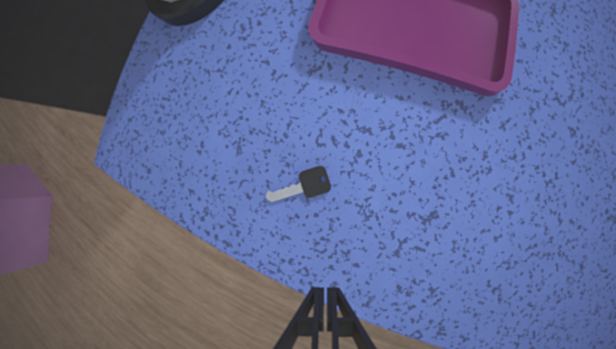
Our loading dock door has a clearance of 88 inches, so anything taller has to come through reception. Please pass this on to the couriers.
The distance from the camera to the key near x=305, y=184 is 8 inches.
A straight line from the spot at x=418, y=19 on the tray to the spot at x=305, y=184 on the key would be 5 inches long.
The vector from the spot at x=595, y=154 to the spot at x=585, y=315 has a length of 5 inches.
